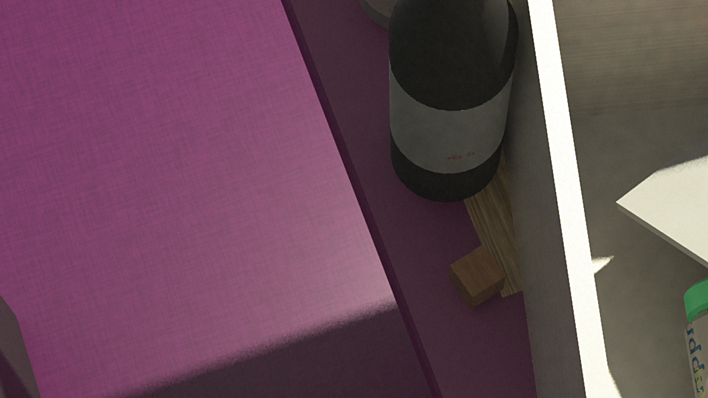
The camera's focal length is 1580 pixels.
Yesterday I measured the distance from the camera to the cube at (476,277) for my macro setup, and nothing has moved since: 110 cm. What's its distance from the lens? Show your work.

Distance from the camera ≈ 110.0 cm (your figure)
Answer: 110.0 cm
